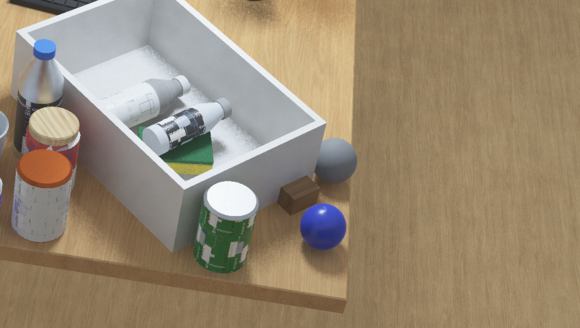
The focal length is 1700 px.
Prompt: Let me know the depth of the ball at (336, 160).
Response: 243 cm

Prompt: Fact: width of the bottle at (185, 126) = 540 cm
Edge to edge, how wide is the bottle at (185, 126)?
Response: 540 cm can't be right. It looks like about 4 cm.

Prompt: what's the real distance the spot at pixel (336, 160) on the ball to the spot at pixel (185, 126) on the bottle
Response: 22 cm

